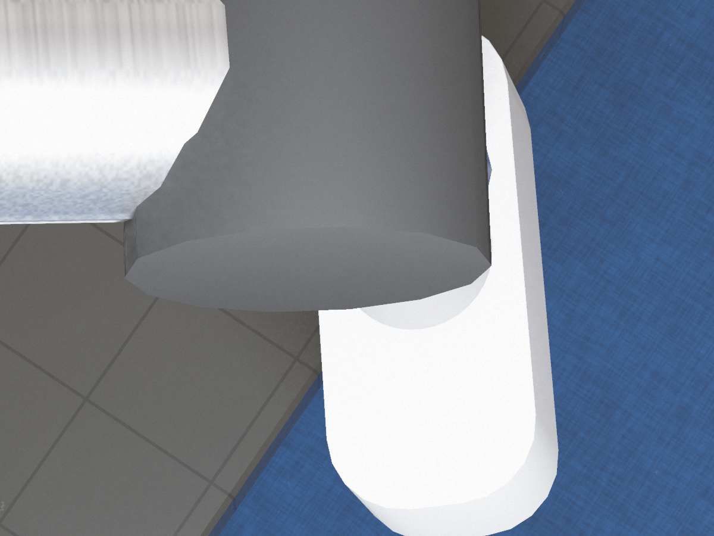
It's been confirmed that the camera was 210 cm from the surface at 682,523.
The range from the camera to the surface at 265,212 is 79.1 cm.
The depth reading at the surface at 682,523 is 210 cm.
